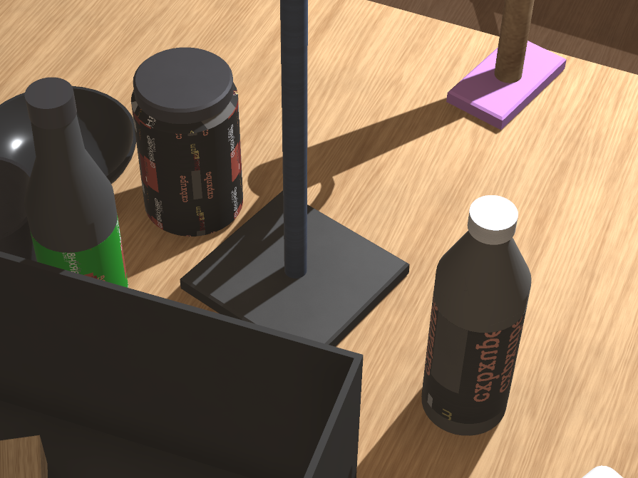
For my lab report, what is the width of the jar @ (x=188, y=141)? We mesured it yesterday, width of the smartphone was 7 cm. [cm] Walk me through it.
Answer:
Distance ~ 98.7 cm
Edge pixels: (137, 146), (240, 137)
Span in the image = sqrt((240 - 137)**2 + (146 - 137)**2) = 103 px
Focal length ~ 1290 px
True span = distance * span in the image / focal length = 98.7 * 103 / 1290 = 7.9 cm
